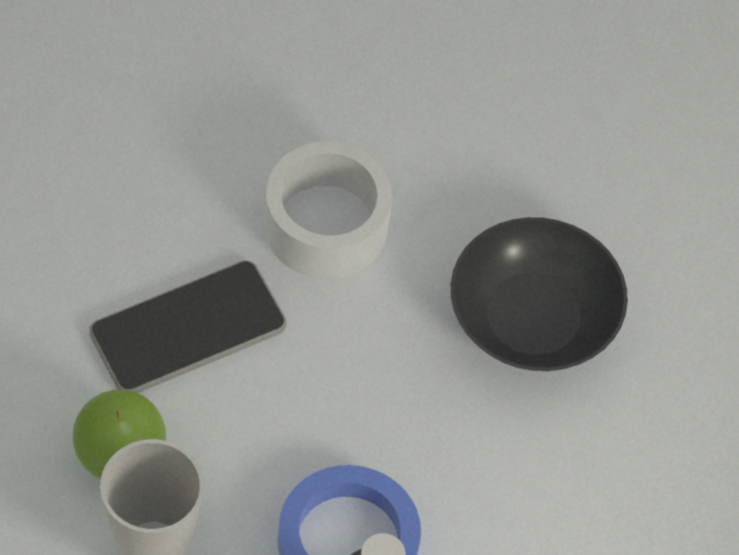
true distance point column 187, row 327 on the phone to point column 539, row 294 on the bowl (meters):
0.28
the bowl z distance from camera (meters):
2.11
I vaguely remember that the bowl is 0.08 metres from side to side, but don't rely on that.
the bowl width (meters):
0.14
